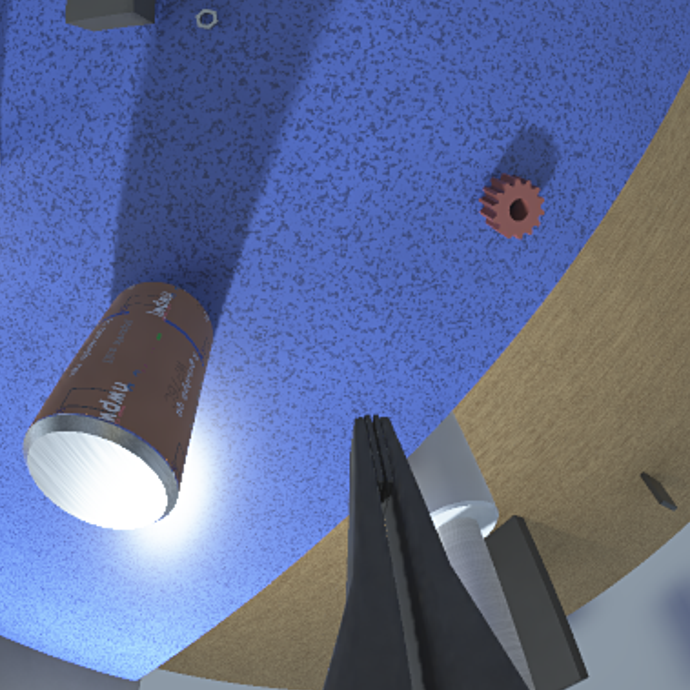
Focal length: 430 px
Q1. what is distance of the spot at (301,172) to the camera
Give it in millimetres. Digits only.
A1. 205

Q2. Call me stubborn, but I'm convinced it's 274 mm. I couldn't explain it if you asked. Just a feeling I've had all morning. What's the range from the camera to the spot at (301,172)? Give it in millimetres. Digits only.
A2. 205

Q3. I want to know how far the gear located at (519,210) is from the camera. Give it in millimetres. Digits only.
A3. 223

